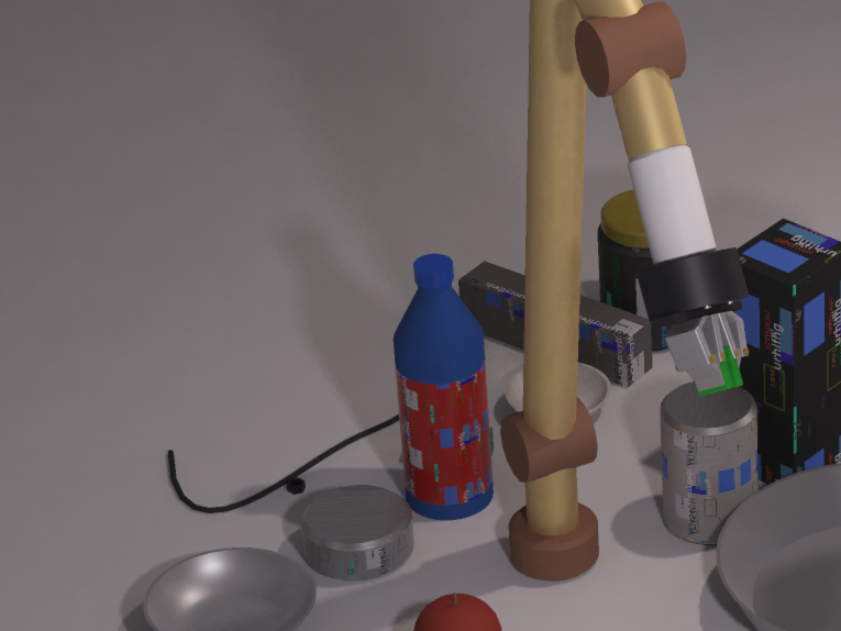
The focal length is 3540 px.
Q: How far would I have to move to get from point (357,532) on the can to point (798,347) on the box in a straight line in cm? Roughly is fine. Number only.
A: 37
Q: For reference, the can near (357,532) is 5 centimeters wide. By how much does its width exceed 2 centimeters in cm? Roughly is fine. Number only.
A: 3
